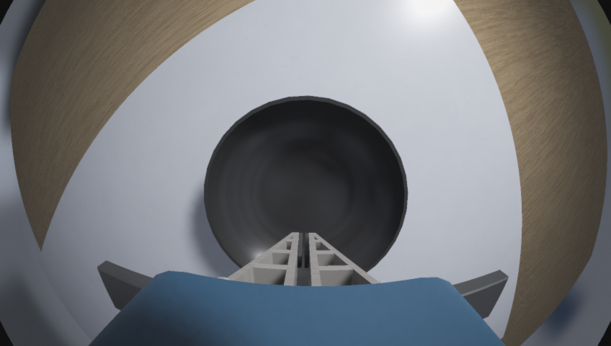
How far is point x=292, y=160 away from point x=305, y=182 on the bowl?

2.1 cm.

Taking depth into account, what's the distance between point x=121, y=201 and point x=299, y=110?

24.8 cm.

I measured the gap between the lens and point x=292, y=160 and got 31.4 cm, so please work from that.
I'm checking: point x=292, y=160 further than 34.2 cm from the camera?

No.

